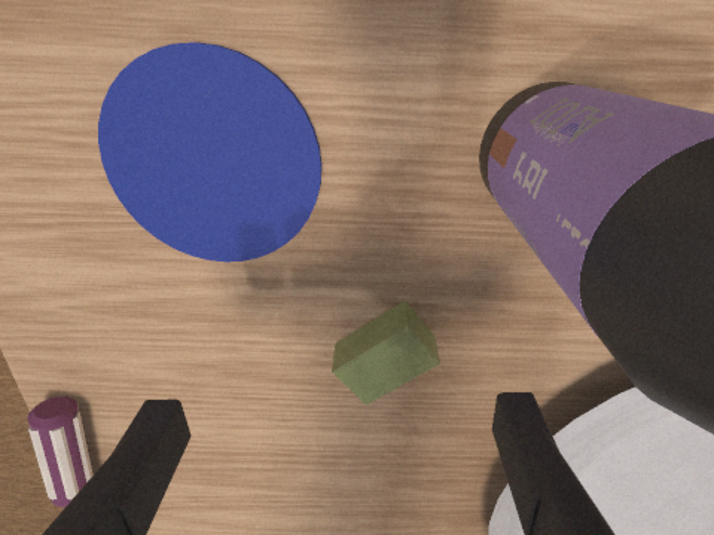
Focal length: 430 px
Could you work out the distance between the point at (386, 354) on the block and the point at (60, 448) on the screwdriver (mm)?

176 mm

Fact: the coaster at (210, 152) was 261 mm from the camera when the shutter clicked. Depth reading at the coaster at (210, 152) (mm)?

261 mm

